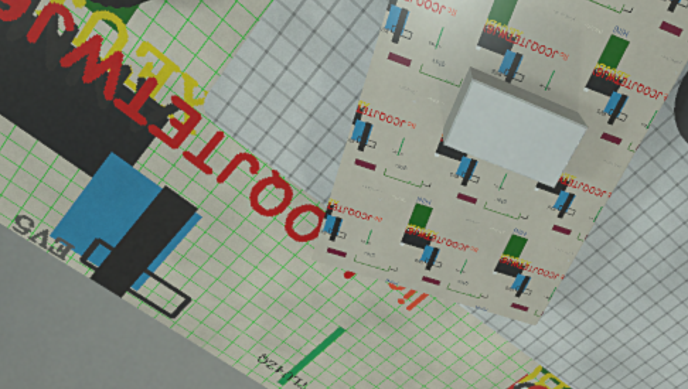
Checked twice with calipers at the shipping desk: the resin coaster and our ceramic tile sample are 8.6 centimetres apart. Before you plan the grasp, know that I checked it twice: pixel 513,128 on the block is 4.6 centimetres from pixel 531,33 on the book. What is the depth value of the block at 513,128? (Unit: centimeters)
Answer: 27.1
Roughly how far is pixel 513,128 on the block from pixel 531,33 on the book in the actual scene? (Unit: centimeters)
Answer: 4.6
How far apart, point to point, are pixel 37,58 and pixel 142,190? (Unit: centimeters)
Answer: 8.4
